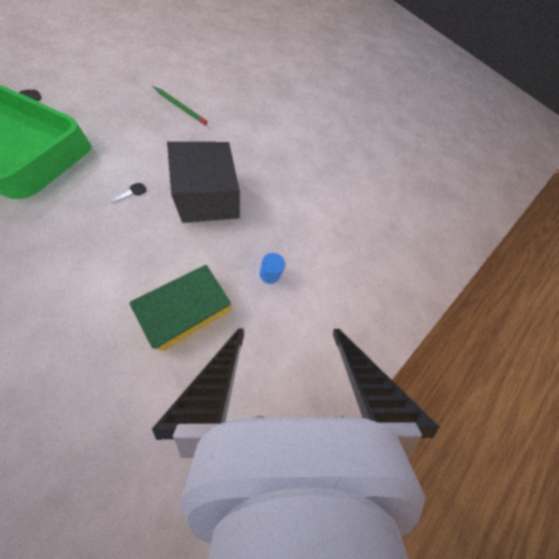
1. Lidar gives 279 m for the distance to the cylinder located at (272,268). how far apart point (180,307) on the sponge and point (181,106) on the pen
405 mm
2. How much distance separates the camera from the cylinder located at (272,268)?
279 m can't be right. It looks like about 279 mm.
